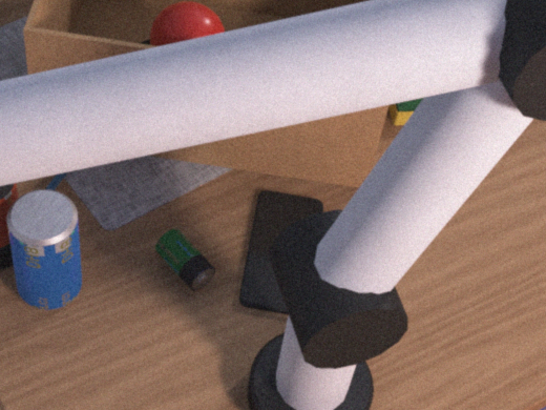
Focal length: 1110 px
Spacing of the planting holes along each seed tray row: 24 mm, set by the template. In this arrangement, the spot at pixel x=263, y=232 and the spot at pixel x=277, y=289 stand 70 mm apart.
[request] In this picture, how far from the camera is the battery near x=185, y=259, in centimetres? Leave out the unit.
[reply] 108.9
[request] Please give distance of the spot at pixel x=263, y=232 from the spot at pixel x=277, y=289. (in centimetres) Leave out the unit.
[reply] 7
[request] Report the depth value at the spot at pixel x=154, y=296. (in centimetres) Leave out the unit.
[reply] 109.5
